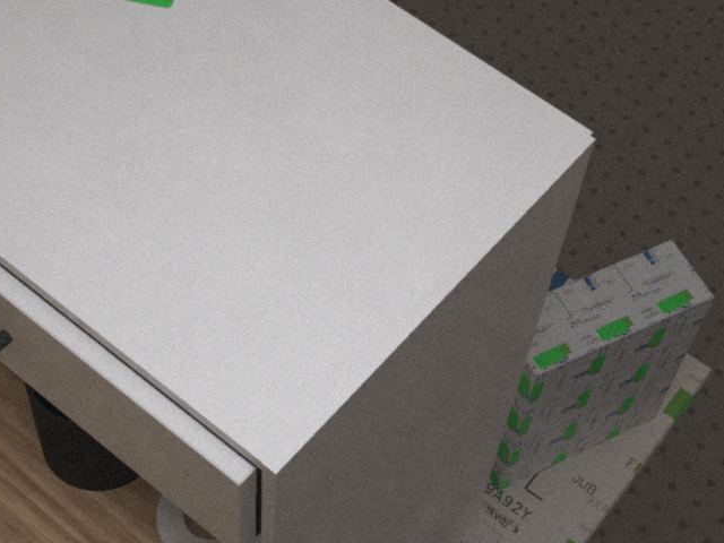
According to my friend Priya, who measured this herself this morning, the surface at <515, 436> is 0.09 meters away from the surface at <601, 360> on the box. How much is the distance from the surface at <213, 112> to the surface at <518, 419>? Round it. 0.41 meters.
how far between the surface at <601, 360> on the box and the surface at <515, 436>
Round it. 0.09 meters.
